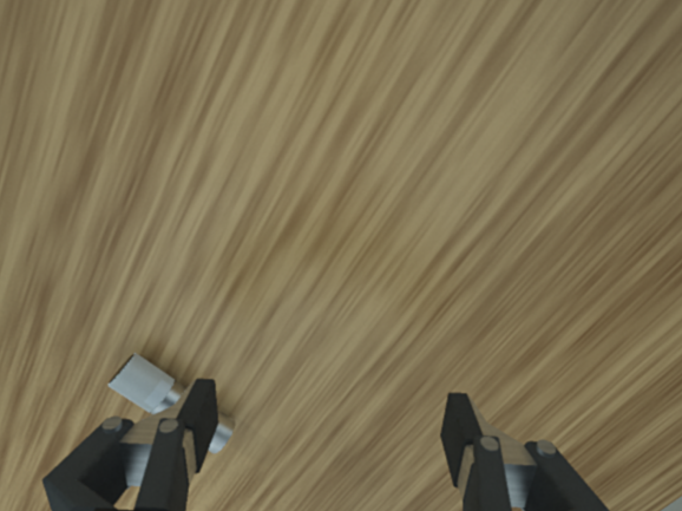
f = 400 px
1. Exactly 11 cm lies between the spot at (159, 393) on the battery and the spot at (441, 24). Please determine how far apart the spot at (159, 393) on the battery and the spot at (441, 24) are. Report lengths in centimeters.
11 centimetres.
